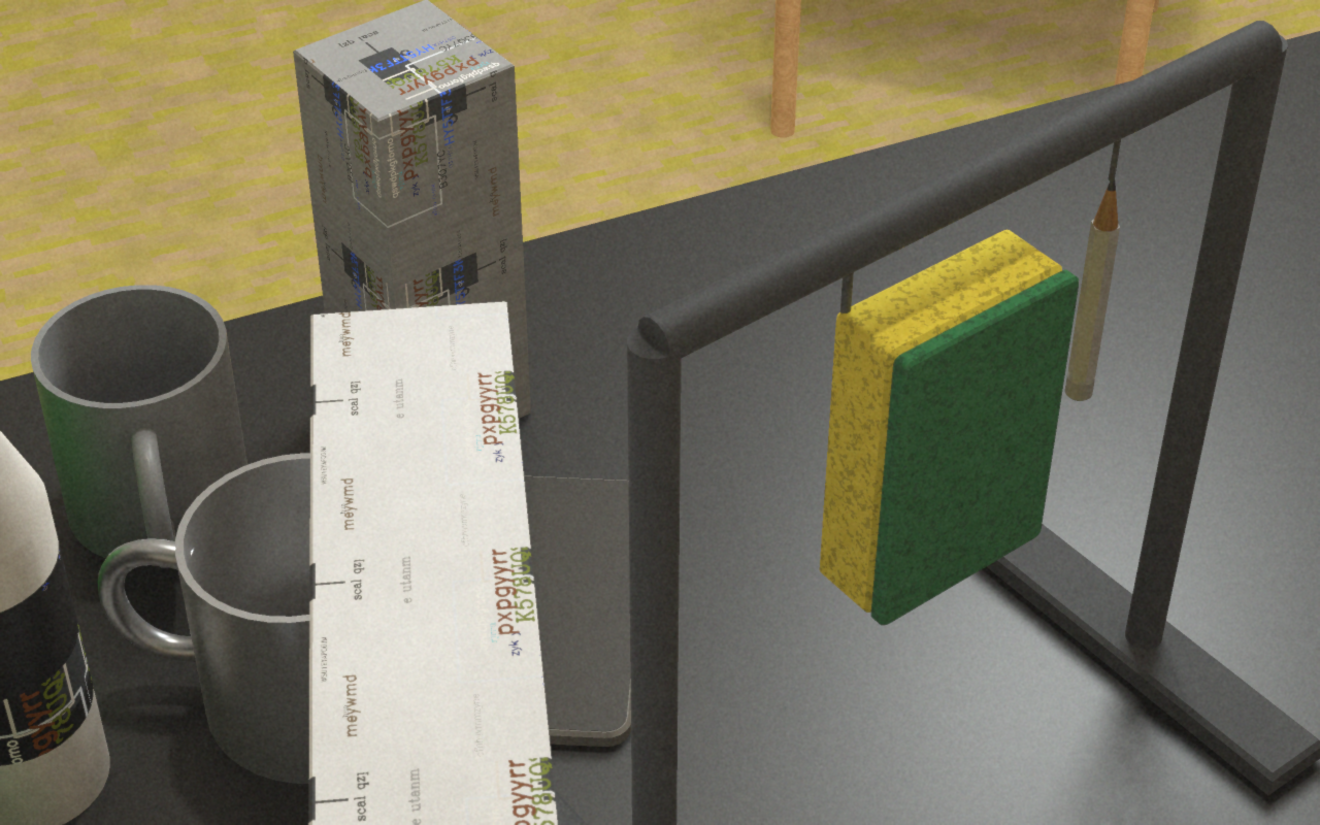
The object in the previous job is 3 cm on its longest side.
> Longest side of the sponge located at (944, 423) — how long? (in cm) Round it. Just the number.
12
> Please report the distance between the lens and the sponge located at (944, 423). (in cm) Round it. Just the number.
68
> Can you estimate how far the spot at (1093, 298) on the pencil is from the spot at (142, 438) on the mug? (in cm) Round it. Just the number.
38
